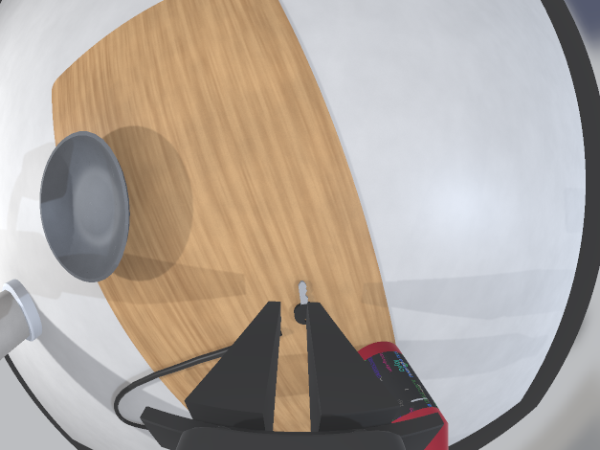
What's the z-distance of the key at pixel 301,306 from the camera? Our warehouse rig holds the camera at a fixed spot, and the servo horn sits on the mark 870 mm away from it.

169 mm.

